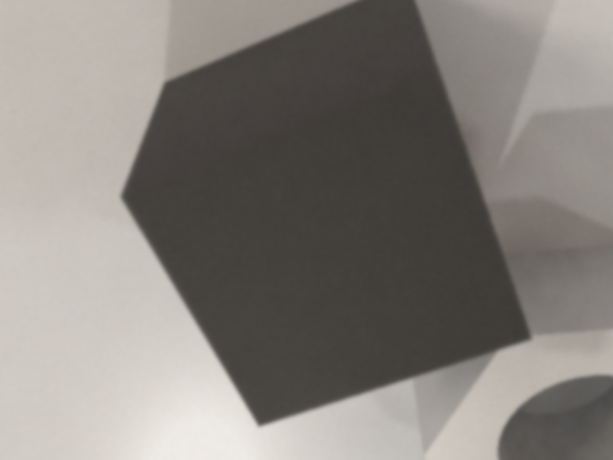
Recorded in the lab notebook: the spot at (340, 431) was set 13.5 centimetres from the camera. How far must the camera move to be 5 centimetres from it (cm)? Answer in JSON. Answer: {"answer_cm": 8.5}
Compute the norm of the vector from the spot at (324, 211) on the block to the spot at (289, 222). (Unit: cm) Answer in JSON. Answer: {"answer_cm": 0.3}
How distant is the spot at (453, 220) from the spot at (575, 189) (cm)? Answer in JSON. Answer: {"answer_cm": 3.8}
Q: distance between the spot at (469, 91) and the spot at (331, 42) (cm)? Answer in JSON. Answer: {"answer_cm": 2.2}
